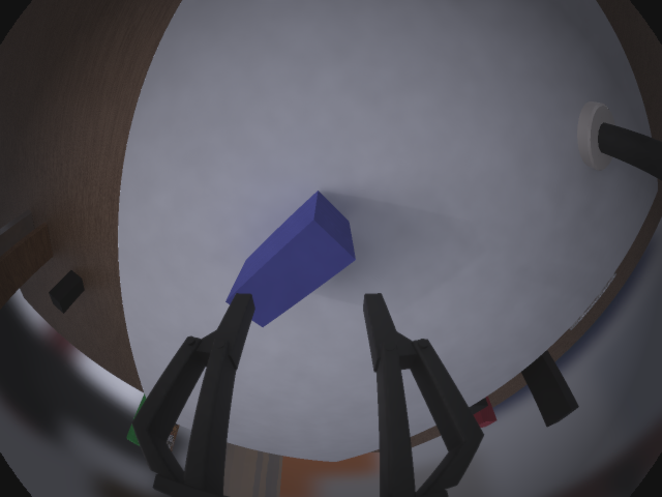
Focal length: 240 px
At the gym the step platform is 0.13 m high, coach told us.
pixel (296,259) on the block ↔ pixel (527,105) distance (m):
0.27
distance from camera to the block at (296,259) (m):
0.17
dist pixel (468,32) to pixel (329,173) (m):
0.19
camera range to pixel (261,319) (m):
0.2
